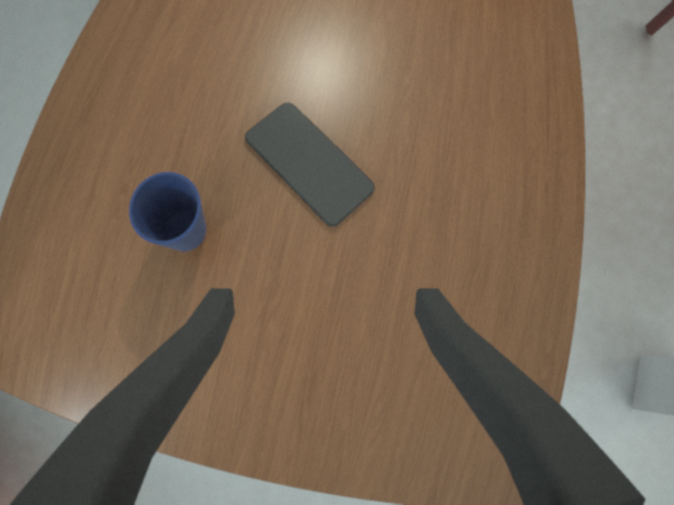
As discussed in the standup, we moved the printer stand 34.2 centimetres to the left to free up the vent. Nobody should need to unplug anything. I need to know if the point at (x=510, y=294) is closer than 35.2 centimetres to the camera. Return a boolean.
false
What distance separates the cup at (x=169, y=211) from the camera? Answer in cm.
45.6
